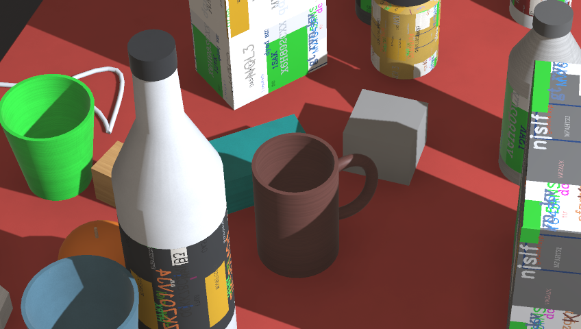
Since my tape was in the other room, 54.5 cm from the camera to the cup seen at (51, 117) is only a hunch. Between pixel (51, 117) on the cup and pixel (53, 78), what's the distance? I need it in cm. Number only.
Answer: 4
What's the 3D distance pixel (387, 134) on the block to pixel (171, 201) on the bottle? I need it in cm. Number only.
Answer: 29.6
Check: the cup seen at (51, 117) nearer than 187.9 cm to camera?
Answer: yes
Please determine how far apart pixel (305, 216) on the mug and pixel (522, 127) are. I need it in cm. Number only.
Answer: 19.8
